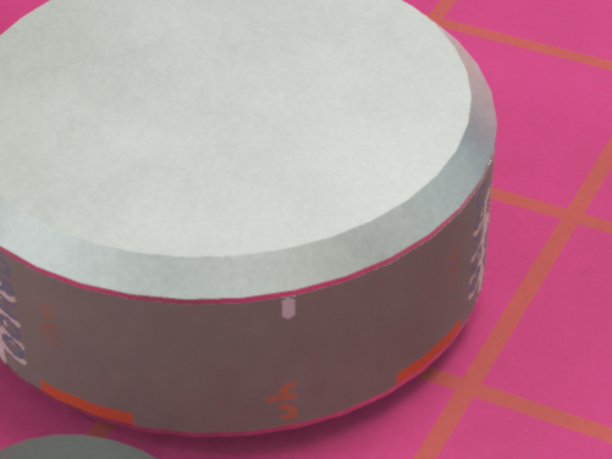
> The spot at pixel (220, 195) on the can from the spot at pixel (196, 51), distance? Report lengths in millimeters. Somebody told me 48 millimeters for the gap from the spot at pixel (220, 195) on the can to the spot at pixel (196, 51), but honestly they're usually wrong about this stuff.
36
